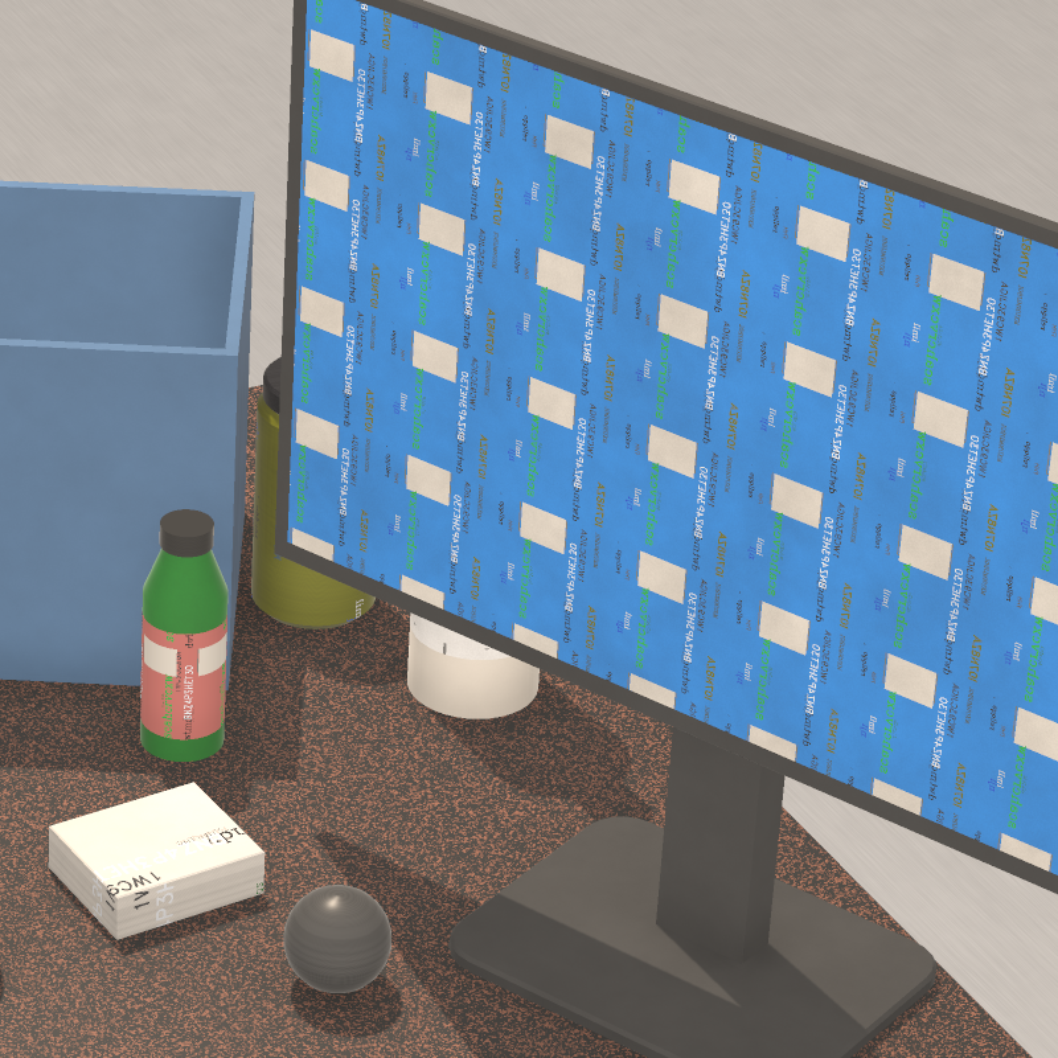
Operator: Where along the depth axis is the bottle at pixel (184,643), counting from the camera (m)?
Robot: 2.67
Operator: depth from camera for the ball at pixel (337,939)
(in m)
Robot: 2.5
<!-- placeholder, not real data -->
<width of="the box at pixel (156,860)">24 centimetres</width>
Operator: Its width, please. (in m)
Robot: 0.1
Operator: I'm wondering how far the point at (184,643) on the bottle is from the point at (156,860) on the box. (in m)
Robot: 0.15
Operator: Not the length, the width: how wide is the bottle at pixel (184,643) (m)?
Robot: 0.05
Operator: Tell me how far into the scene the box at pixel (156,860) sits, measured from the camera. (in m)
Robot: 2.58
